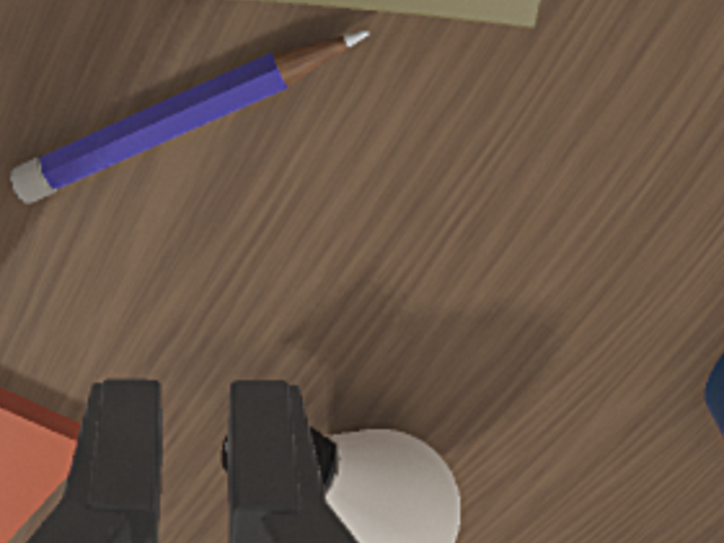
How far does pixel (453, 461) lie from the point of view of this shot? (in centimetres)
~30.2 cm.
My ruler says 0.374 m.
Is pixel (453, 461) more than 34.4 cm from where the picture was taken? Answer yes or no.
Yes.
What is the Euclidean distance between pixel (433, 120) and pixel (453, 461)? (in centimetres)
~17.8 cm.
